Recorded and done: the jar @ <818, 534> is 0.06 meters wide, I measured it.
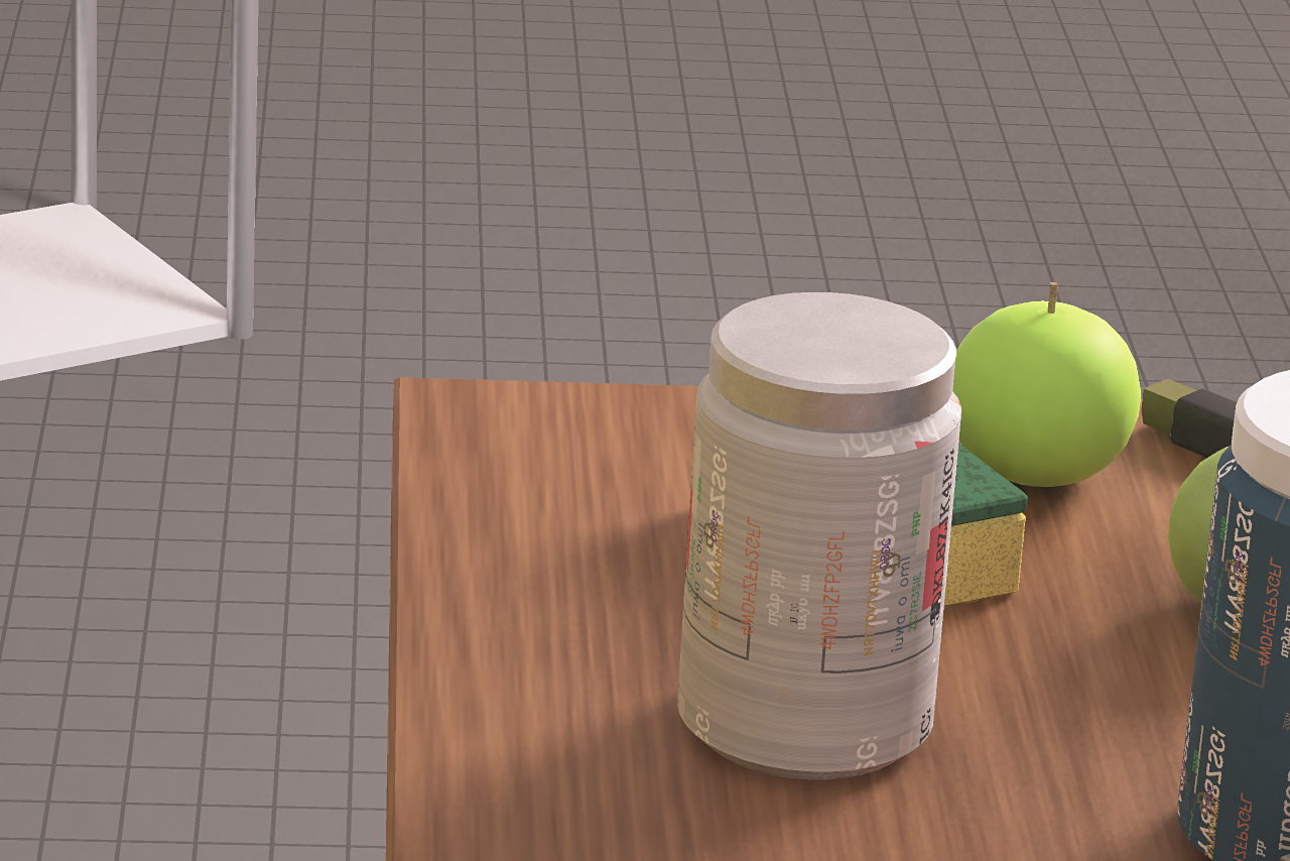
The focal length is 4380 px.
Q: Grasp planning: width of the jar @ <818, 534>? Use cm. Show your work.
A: True size = 6.0 cm (from the question)
No estimate is needed, so the answer is 6.0 cm.
